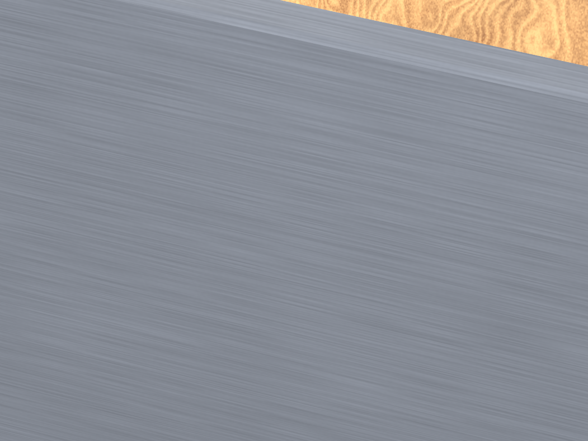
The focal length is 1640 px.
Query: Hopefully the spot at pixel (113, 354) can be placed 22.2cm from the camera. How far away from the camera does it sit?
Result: Around 34.3cm
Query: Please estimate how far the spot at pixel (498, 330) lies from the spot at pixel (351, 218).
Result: Around 3.7cm
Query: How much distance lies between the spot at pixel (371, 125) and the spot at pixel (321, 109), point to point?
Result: Around 0.9cm
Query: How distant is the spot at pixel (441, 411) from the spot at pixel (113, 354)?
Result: Around 7cm
